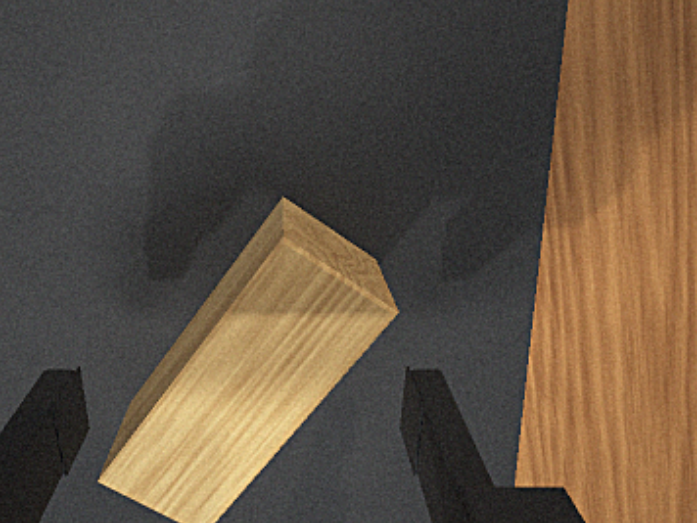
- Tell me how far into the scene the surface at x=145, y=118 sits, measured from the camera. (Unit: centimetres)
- 14 centimeters.
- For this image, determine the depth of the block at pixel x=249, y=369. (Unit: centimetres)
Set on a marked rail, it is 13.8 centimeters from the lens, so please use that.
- 13.8 centimeters.
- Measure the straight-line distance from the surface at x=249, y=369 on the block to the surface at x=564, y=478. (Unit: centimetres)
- 15.1 centimeters.
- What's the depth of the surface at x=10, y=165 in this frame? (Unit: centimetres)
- 14 centimeters.
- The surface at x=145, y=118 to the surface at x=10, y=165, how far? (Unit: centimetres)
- 4.6 centimeters.
